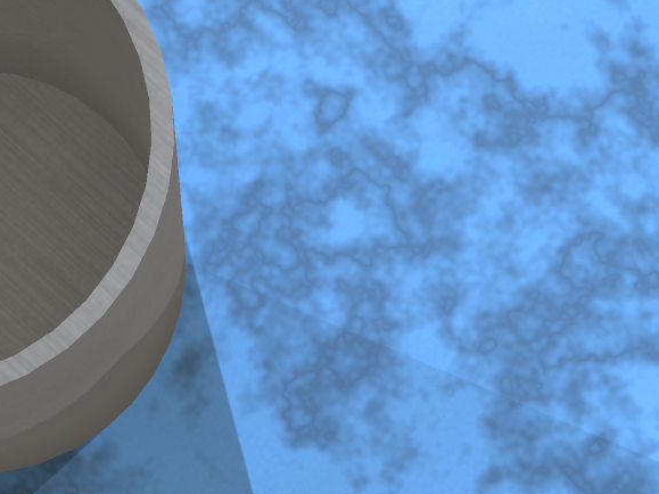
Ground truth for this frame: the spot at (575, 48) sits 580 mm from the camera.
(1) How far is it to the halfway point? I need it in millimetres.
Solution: 290 mm
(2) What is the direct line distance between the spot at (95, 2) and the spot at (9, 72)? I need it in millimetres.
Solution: 113 mm
